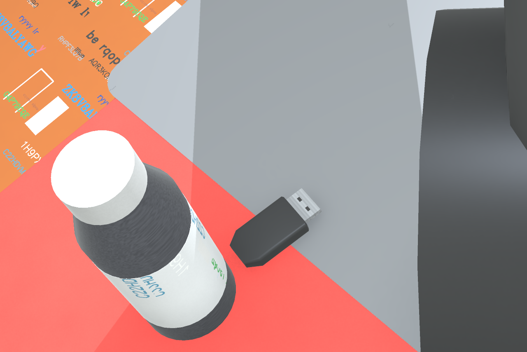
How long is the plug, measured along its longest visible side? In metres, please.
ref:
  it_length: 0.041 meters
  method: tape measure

0.041

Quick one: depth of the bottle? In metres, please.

0.344

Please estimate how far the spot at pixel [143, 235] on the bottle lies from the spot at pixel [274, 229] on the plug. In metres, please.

0.093

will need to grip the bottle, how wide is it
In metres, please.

0.041

